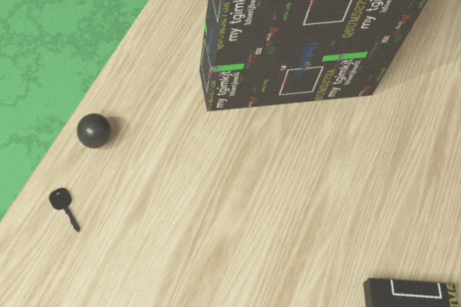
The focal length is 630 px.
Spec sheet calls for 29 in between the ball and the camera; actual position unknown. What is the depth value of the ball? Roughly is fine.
27 in.
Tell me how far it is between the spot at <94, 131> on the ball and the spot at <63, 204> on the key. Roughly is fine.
My estimate is 3 in.
